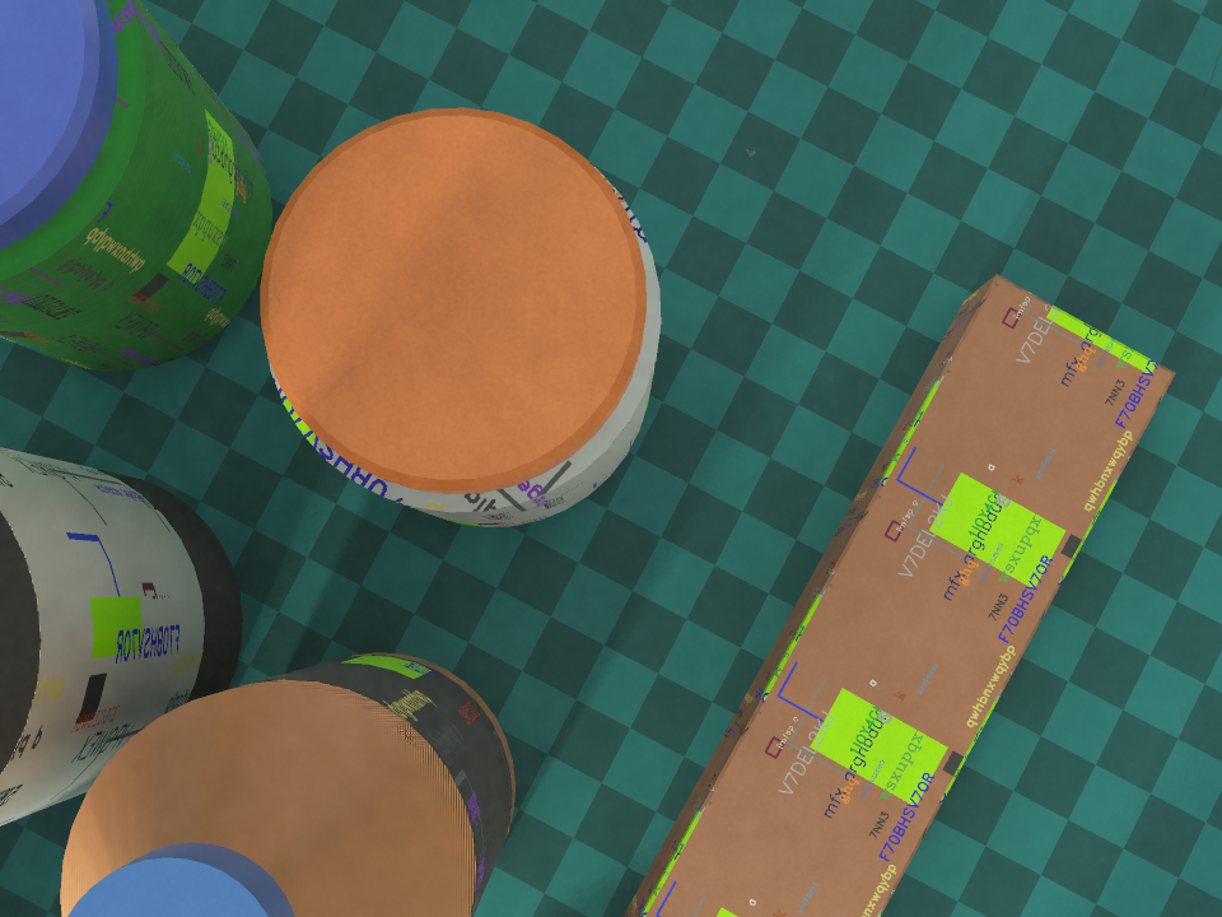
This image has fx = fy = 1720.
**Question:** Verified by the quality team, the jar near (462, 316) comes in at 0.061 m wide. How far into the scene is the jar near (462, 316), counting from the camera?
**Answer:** 0.251 m.

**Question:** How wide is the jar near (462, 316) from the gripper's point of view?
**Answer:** 0.061 m.

